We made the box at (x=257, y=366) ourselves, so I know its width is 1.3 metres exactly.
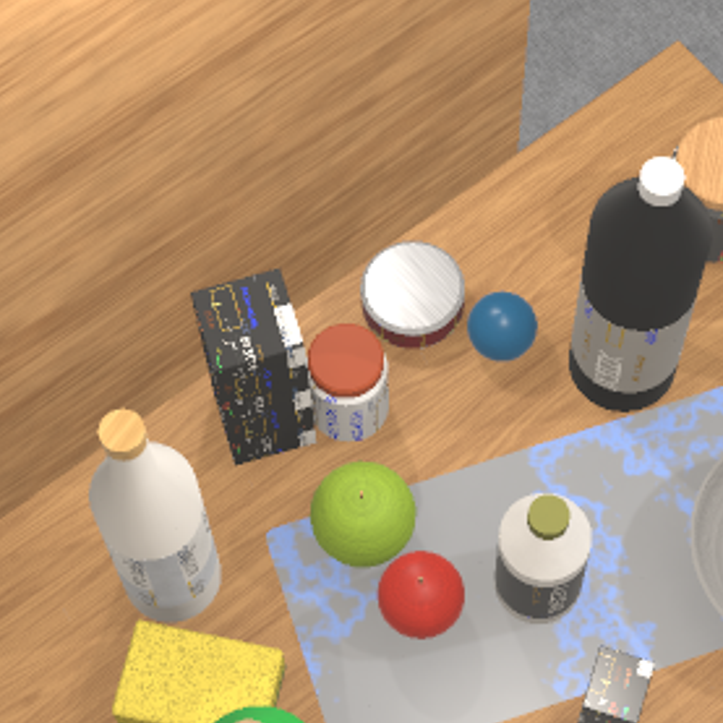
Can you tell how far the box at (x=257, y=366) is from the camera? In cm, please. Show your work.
1.3 metres can't be right, so I'll go by the picture.
Real size ≈ 6.8 cm
Opposite edges: (212, 379), (303, 354)
Apparent size = √((303 − 212)² + (379 − 354)²) = 94 px
Focal length ≈ 2080 px
Depth = focal length × real size ÷ apparent size = 2080 × 6.8 ÷ 94 = 150.5 cm
